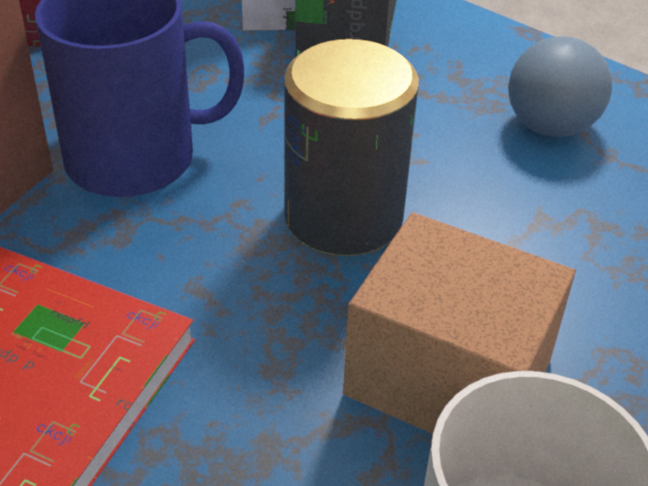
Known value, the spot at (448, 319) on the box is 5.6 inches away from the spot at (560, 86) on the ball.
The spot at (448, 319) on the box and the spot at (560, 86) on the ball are 5.6 inches apart.
